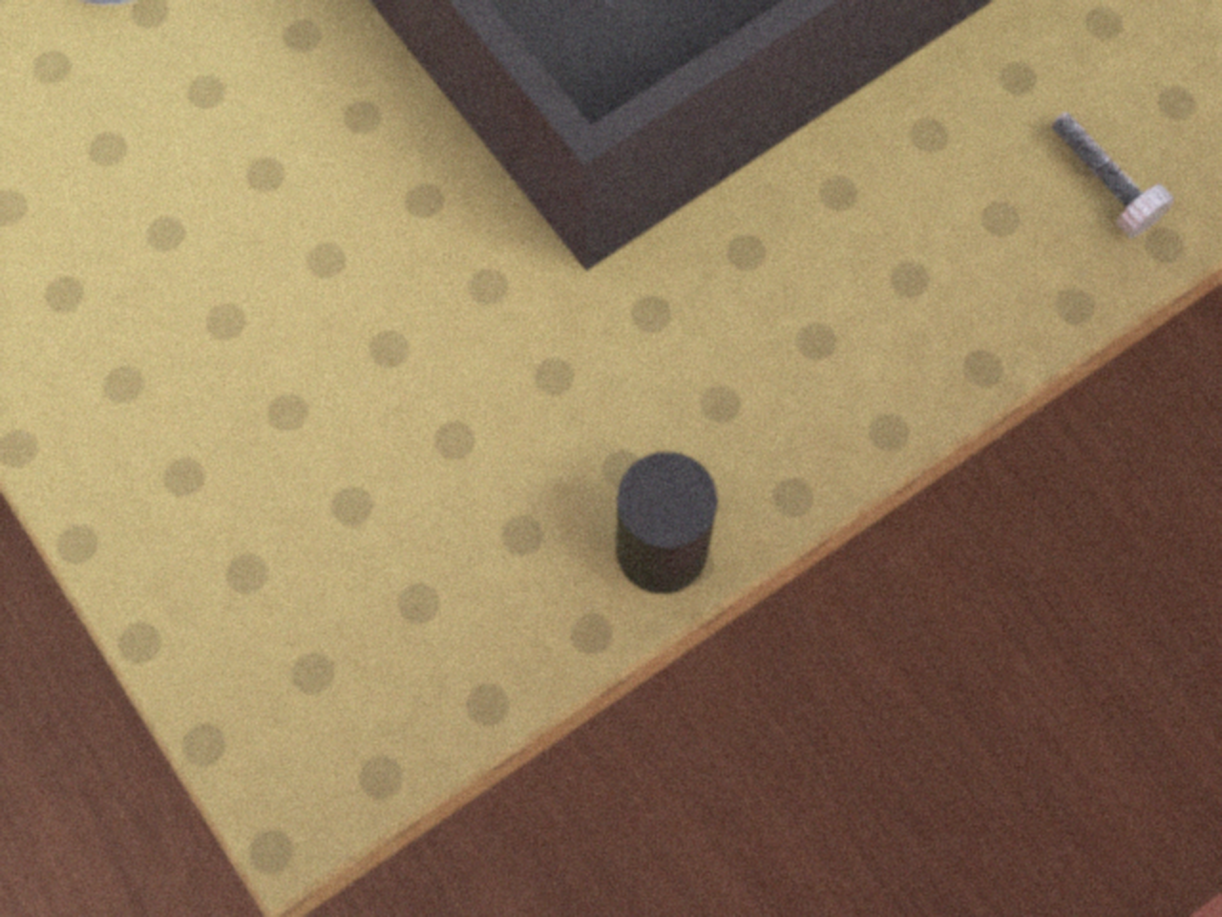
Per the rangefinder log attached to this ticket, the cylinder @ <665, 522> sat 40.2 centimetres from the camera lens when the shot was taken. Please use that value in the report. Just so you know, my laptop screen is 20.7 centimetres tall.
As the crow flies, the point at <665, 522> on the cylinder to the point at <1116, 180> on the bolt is 15.5 centimetres.
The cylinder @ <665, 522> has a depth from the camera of 40.2 centimetres.
